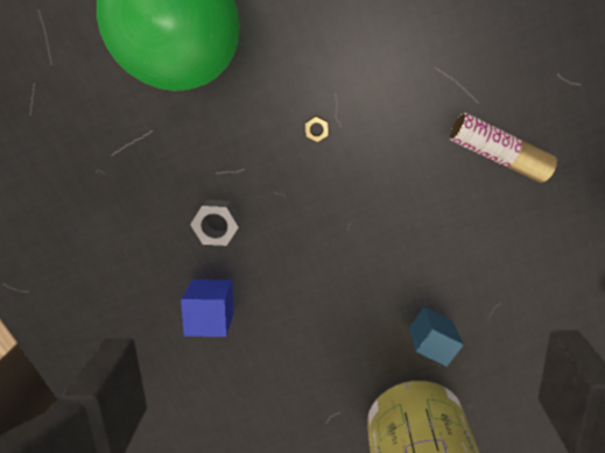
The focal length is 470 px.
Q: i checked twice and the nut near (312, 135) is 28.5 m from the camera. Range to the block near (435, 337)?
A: 30.5 centimetres
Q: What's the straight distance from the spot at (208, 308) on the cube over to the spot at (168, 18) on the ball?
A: 17.3 centimetres
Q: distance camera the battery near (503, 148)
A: 26.9 centimetres
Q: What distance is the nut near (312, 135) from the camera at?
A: 28.5 m can't be right. It looks like about 28.5 centimetres.
